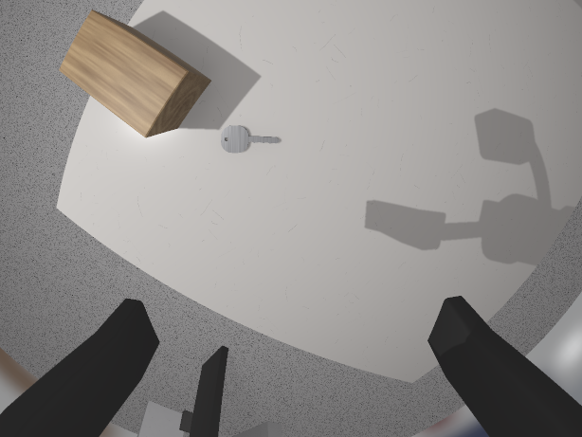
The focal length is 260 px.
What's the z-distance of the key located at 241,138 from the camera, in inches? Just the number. 9
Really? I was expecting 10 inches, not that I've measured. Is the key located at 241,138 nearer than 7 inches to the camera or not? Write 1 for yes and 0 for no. 0
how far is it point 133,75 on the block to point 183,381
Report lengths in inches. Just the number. 86
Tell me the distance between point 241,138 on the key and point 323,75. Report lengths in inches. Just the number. 4
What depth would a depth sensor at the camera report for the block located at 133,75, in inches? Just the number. 6
